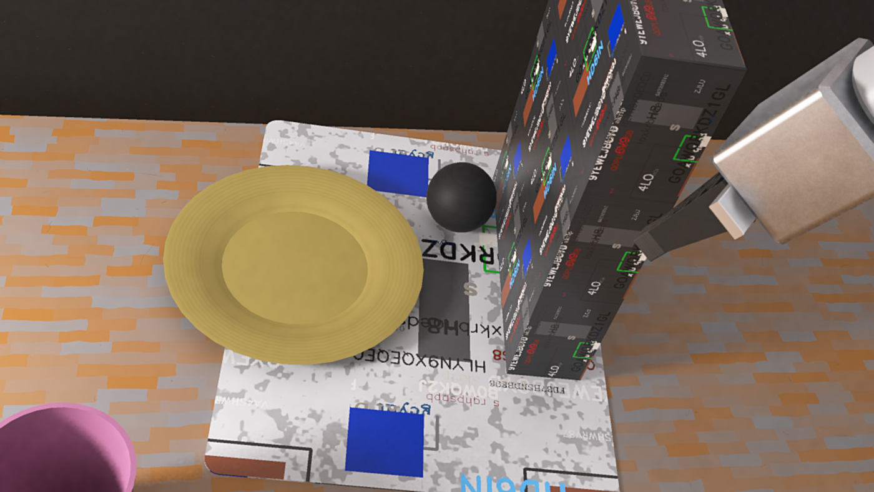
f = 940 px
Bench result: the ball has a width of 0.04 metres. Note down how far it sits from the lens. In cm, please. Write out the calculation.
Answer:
Actual size ≈ 4.0 cm, as given
Opposite edges: (426, 197), (496, 197)
Size in the image = 496 - 426 = 70 px
Depth = focal length · actual size / size in the image = 940 · 4.0 / 70 = 53.7 cm
